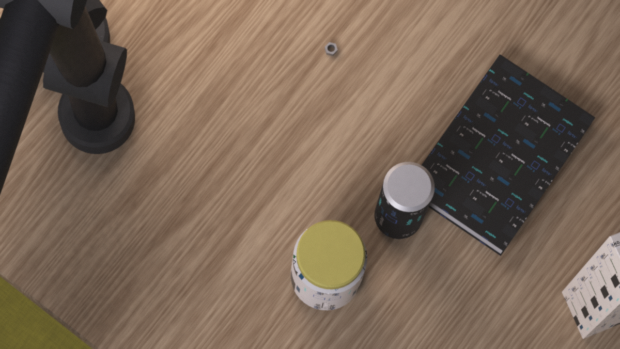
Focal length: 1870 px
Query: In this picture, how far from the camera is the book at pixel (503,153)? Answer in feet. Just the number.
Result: 6.7
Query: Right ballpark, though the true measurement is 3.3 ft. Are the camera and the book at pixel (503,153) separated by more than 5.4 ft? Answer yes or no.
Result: no
